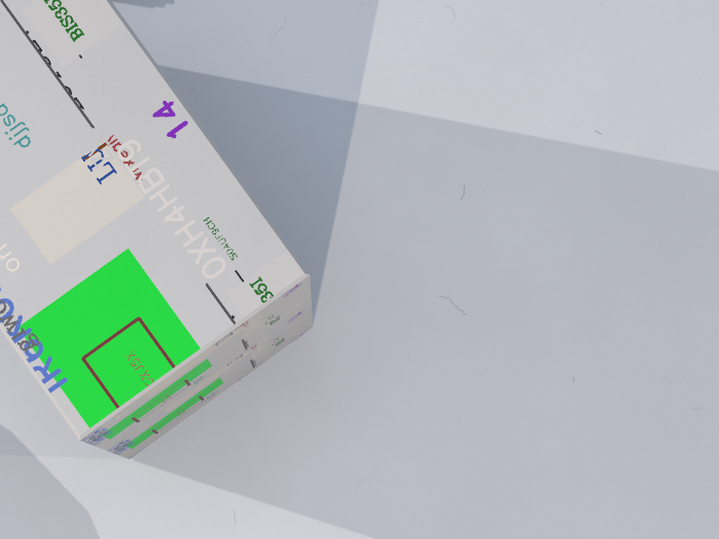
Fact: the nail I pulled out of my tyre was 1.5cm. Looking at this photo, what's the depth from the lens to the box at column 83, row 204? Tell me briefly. Its depth is about 61.5cm.
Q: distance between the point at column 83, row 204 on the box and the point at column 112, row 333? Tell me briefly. 2.9cm or so.
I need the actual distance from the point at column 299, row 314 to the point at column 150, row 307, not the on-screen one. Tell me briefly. ~9cm
